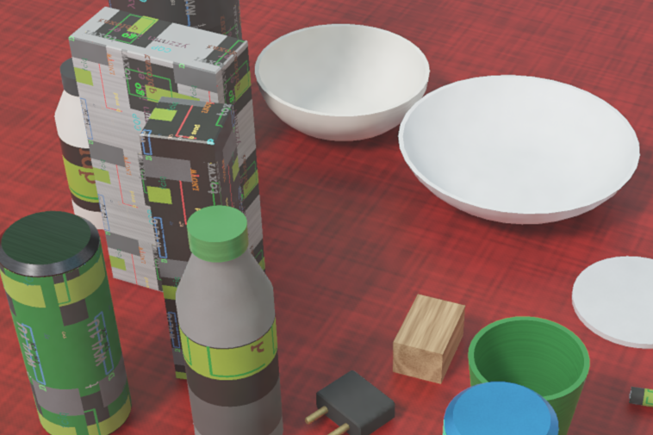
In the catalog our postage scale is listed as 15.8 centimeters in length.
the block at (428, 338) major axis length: 5.3 centimeters
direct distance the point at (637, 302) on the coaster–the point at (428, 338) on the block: 15.5 centimeters
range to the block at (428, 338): 76.7 centimeters
